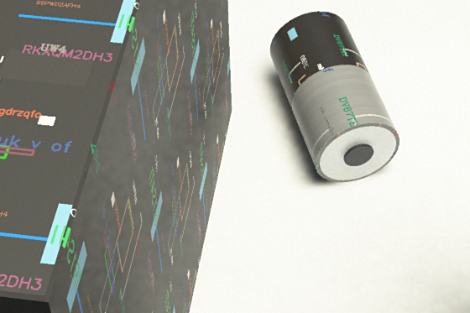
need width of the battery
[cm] 3.2 centimetres
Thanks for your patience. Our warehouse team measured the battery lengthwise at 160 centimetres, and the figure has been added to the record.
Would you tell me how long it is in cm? I think there's been a mix-up: it looks like 6.8 centimetres, not 160 centimetres.
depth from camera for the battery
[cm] 42.7 centimetres
